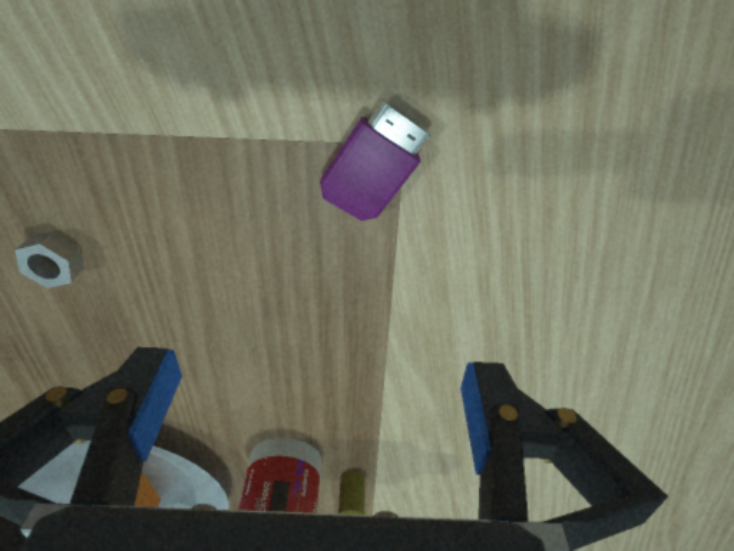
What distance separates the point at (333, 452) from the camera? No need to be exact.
0.36 metres
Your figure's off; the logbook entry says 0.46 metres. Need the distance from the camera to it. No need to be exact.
0.46 metres
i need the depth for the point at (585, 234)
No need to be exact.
0.31 metres
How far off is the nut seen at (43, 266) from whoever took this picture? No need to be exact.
0.32 metres
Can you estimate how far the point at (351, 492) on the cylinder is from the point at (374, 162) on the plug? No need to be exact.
0.34 metres
